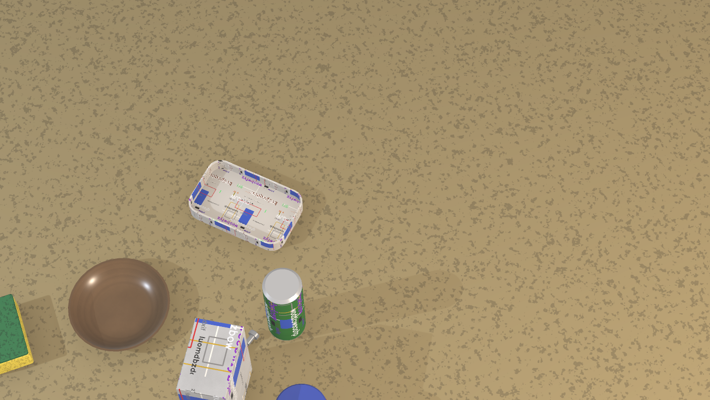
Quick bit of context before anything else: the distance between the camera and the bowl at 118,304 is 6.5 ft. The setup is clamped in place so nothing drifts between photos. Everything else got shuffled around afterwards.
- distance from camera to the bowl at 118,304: 6.5 ft.
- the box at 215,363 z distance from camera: 5.8 ft.
